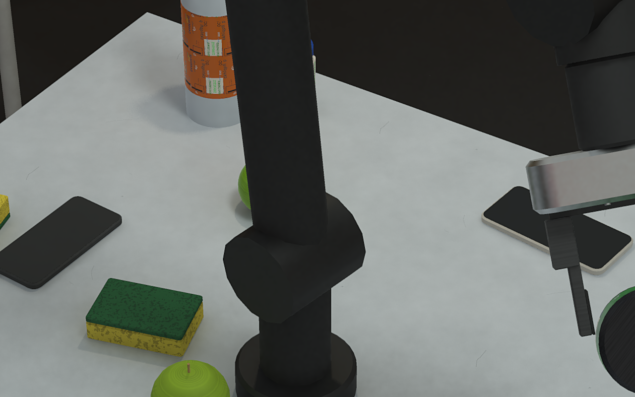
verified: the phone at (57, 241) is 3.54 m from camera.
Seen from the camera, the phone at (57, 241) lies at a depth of 3.54 m.
